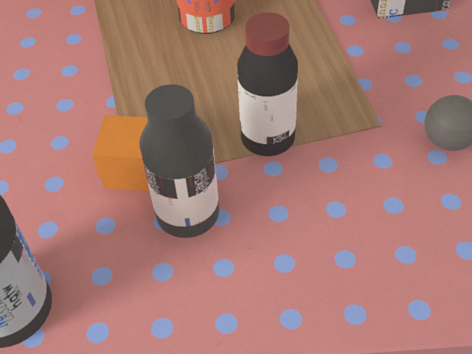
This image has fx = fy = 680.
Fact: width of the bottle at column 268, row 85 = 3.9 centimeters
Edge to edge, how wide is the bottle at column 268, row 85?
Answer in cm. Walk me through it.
Real size ≈ 3.9 cm, as given
So the width is 3.9 cm.
